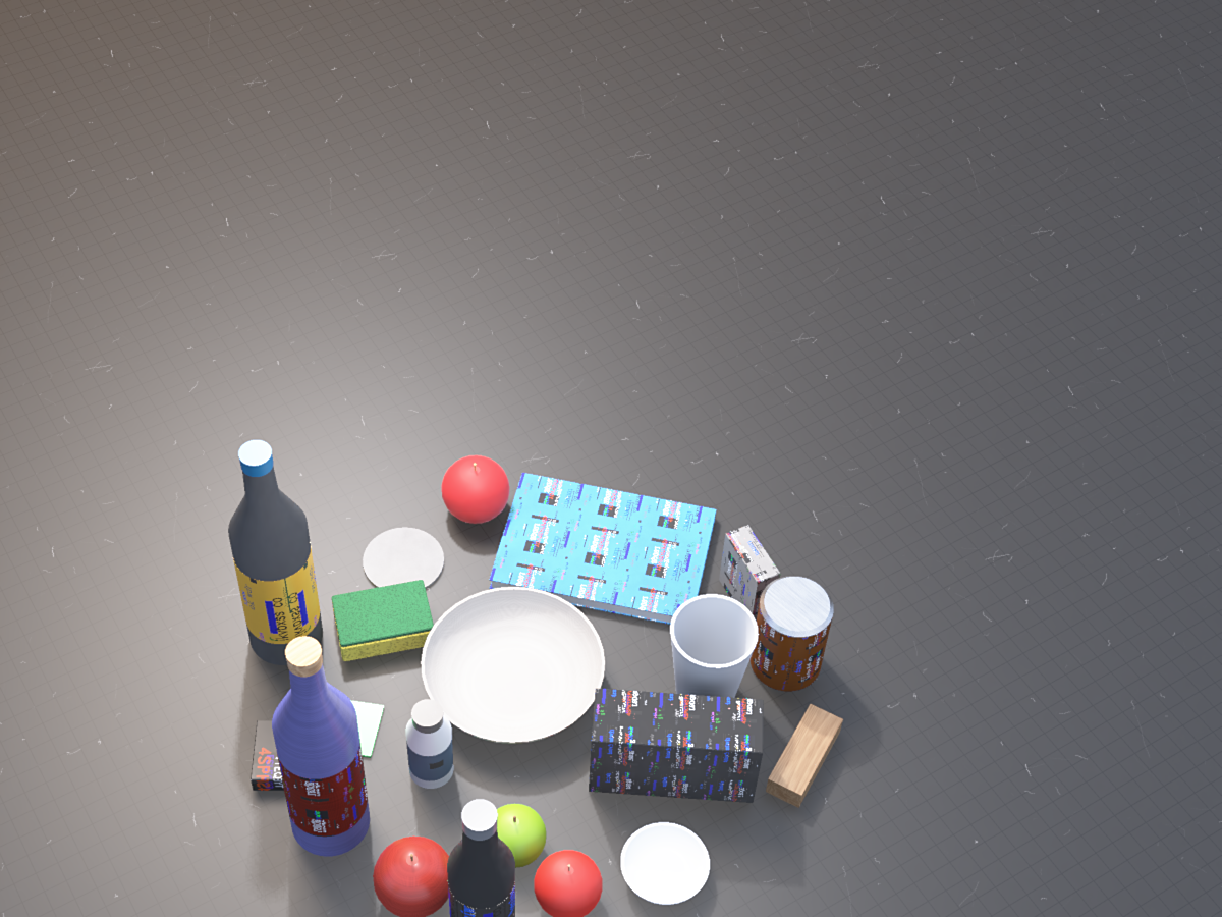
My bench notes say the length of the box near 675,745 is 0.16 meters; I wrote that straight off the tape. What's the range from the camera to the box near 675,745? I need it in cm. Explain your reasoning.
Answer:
Real size ≈ 16.0 cm (from the question)
Edge pixels: (592, 739), (762, 751)
Size in the image = √((762 - 592)² + (751 - 739)²) = 170 px
Focal length ≈ 1890 px
Distance from the camera = focal length × real size / size in the image = 1890 × 16.0 / 170 = 177.9 cm
